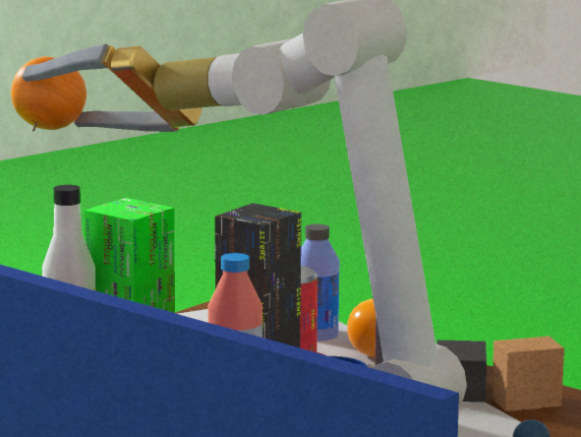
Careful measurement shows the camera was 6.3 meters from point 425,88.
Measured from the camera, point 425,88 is 6.3 meters away.
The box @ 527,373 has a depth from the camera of 1.9 meters.
